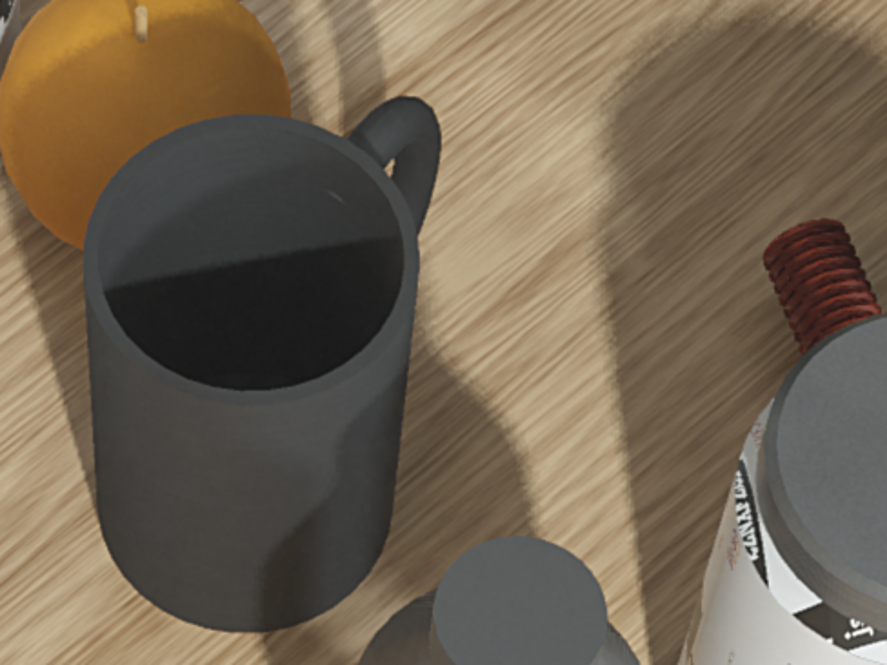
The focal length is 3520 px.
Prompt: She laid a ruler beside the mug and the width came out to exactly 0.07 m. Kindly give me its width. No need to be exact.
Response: 0.07 m

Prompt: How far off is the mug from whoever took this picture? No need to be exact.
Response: 0.84 m

